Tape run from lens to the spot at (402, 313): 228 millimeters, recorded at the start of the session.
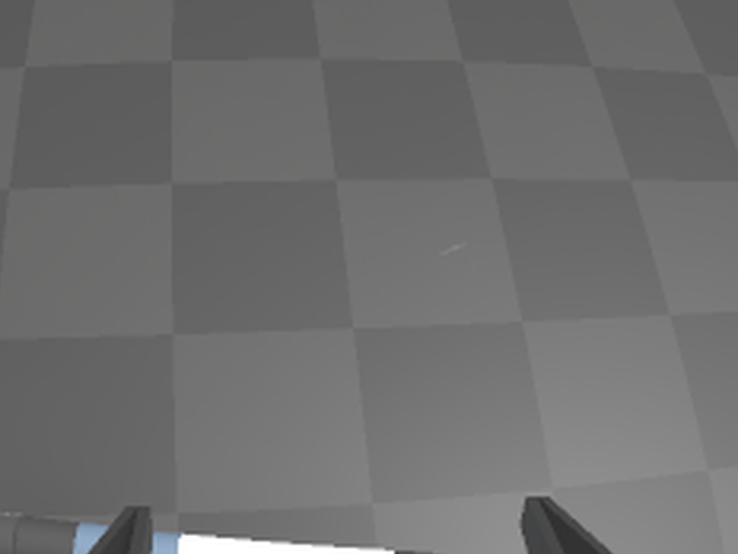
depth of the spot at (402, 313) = 228 millimeters
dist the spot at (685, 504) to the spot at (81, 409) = 154 millimeters
